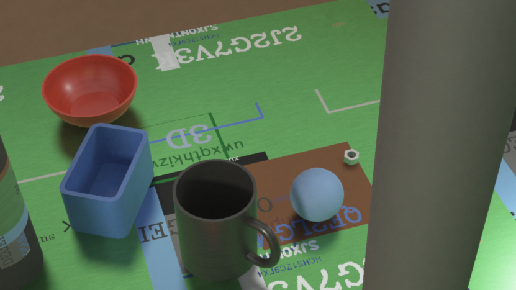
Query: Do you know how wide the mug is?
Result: 8.1 cm.
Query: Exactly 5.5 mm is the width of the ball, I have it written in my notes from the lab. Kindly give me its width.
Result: About 5.5 cm, going by the photo. Is 5.5 mm a typo?
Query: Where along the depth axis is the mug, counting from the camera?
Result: 73.9 cm.
